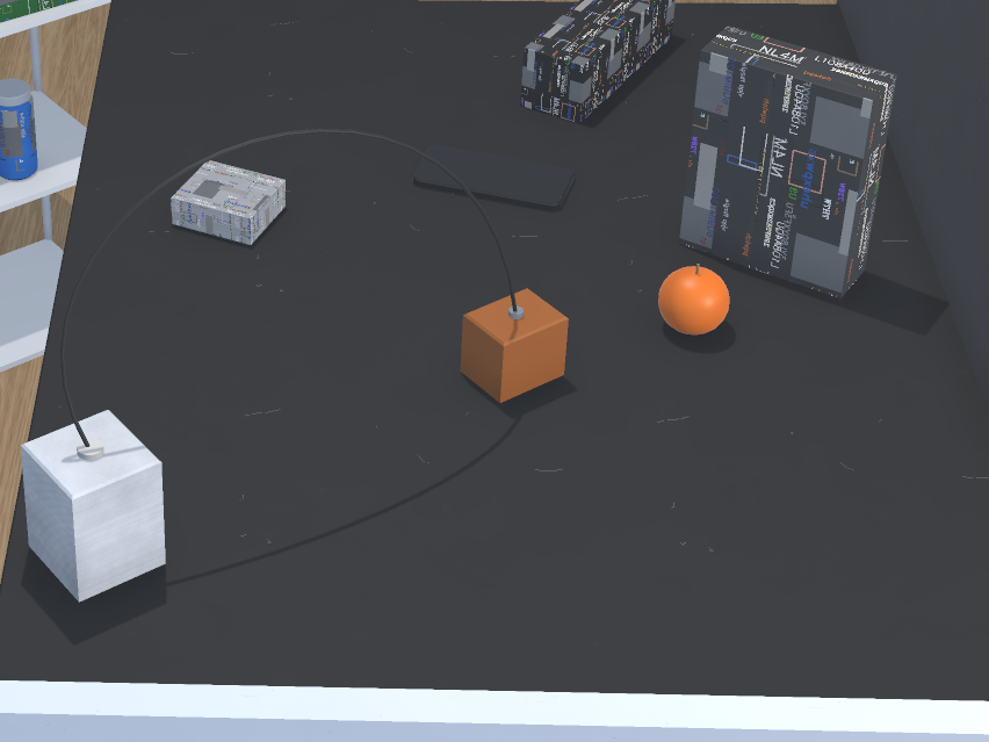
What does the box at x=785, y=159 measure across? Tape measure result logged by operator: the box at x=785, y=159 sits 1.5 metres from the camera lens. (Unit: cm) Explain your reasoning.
Depth = 150.0 cm (your figure)
Endpoints: (690, 146), (879, 177)
Size in pixels = sqrt((879 - 690)^2 + (177 - 146)^2) = 192 px
Focal length: about 2310 px
True size = depth * size in pixels / focal length = 150.0 * 192 / 2310 = 12.5 cm
